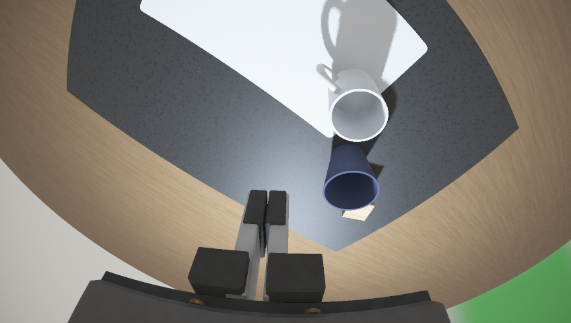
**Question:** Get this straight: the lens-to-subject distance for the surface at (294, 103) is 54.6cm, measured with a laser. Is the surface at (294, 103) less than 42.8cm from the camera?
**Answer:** Nope.

